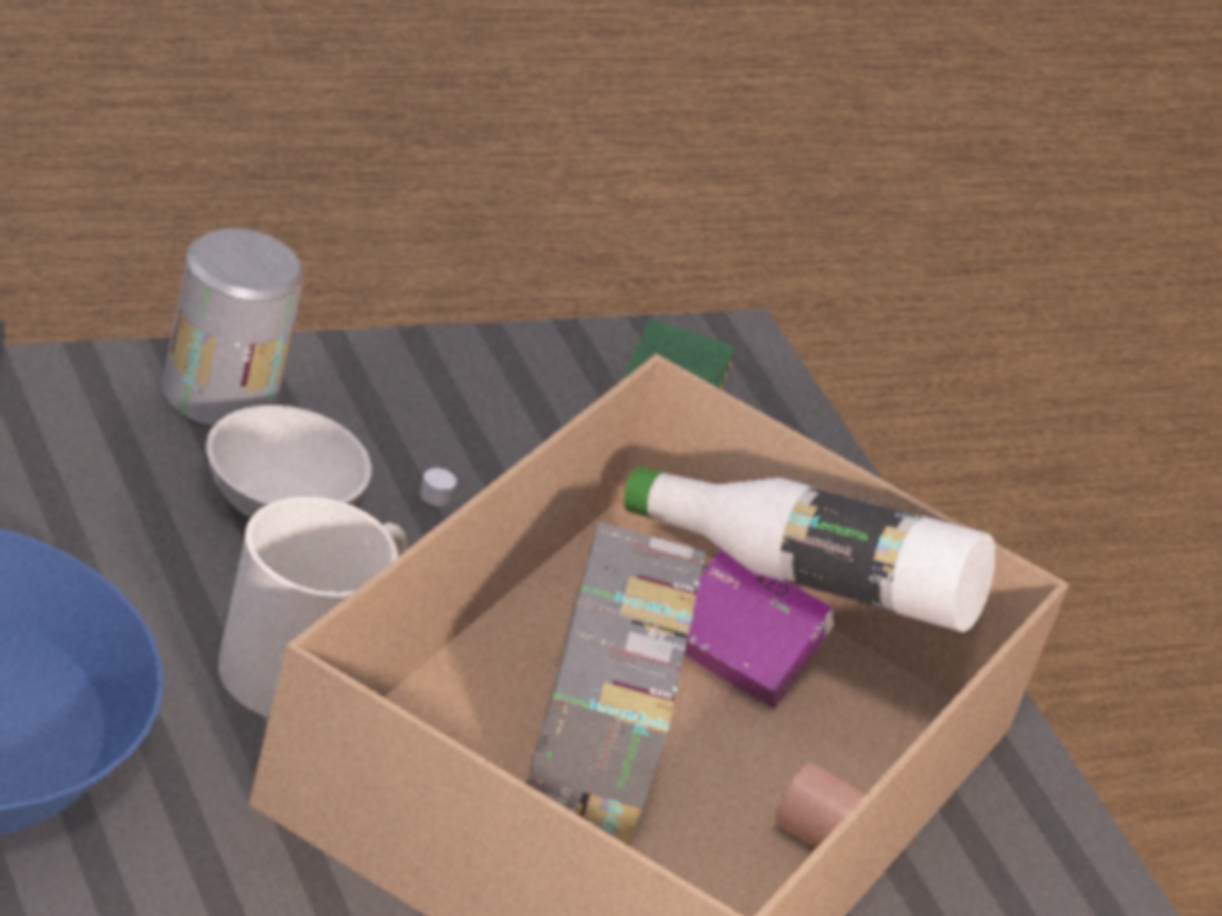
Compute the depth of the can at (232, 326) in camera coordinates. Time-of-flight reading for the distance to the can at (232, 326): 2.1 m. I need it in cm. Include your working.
Depth ≈ 210.0 cm, as given
There's nothing to calculate: the depth is 210.0 cm.
